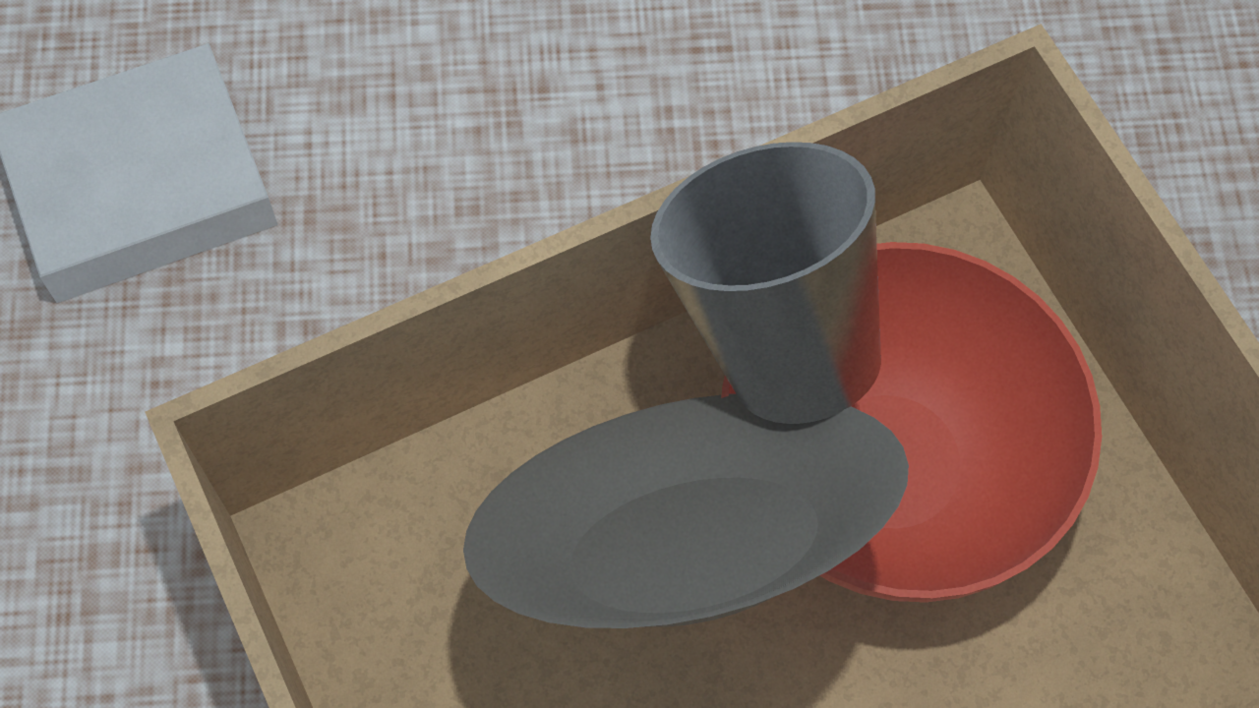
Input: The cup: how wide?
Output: That'd be about 7.8 cm.
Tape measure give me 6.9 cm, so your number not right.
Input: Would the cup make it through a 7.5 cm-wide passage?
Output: yes
